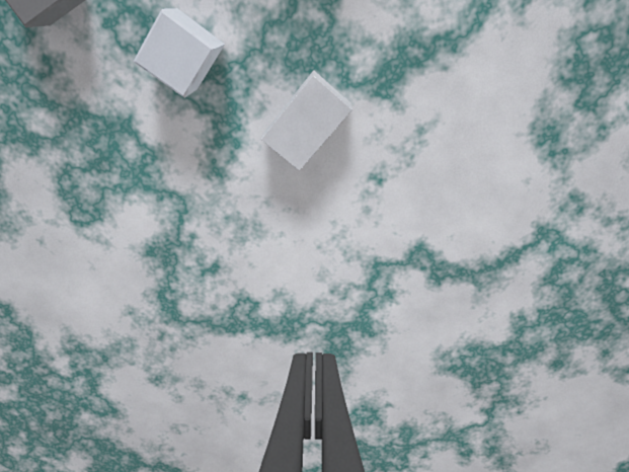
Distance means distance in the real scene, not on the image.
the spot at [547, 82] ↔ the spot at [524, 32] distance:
3.6 centimetres
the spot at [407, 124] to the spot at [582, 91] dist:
11.5 centimetres
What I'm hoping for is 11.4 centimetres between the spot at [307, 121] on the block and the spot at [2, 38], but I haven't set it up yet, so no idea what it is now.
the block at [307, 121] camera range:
31.4 centimetres
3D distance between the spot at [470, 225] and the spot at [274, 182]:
14.8 centimetres
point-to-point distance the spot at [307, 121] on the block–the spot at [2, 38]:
20.3 centimetres
